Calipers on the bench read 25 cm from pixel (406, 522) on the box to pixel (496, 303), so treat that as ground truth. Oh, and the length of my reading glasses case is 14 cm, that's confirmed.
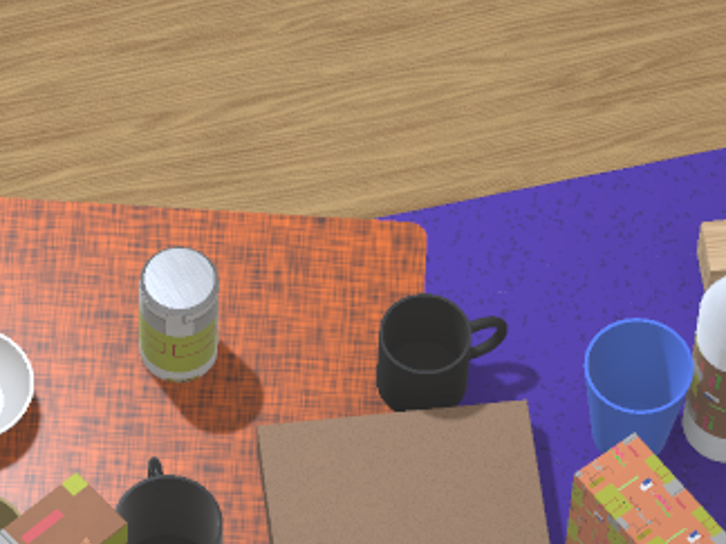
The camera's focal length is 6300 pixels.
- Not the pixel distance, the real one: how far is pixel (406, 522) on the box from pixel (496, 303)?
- 25 cm
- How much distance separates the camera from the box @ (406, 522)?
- 529 cm
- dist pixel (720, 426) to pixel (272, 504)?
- 38 cm
